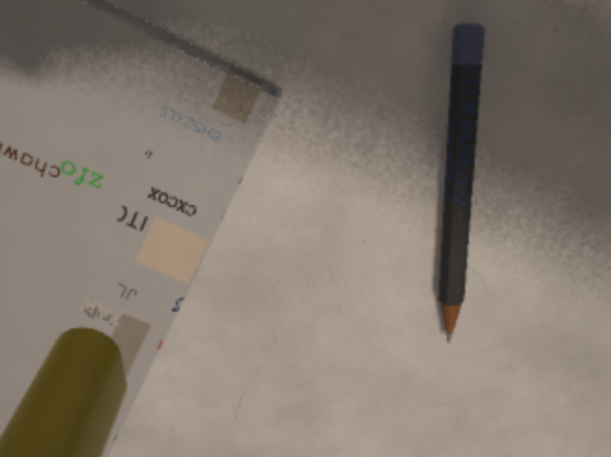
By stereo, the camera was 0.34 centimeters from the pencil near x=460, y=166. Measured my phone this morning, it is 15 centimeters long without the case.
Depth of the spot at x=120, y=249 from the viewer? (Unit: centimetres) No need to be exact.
around 23 centimeters
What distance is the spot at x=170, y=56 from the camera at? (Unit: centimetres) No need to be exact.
around 21 centimeters
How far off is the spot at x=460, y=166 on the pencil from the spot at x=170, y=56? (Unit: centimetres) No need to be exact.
around 9 centimeters
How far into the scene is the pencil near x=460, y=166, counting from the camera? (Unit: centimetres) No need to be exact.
Roughly 23 centimeters. The 0.34 centimeters figure must have the wrong number or unit.
